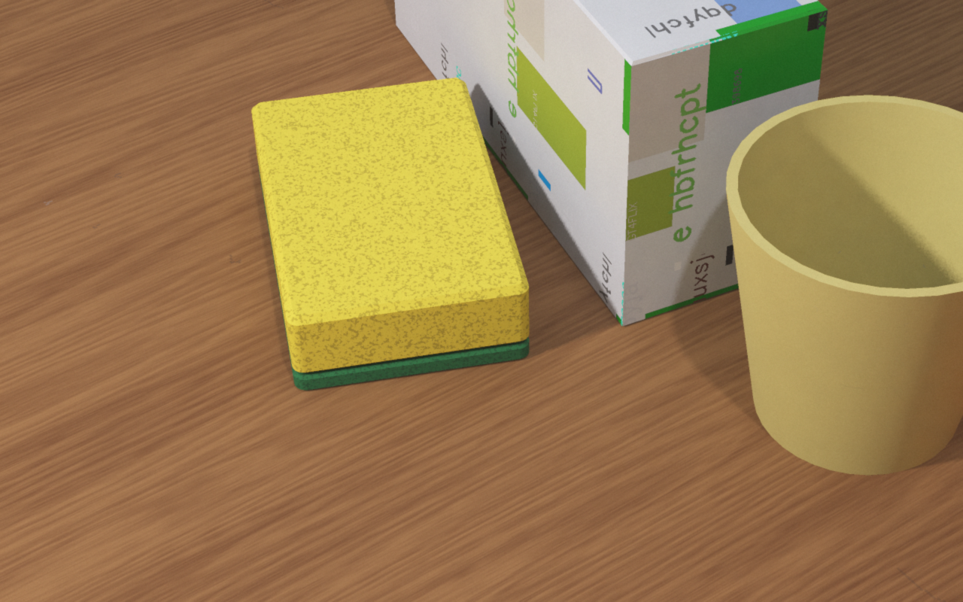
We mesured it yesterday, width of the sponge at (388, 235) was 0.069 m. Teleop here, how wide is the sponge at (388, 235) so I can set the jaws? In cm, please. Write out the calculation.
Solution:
Real size ≈ 6.9 cm (your figure)
Answer: 6.9 cm
